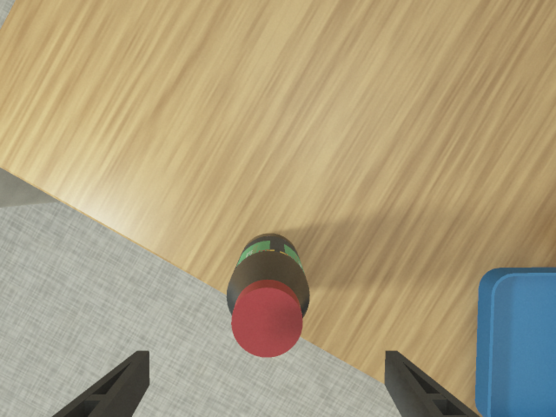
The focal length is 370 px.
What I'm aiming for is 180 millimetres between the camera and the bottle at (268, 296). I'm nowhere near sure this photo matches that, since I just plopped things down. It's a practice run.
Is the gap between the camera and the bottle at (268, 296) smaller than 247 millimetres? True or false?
True
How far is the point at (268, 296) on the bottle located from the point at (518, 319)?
223 millimetres
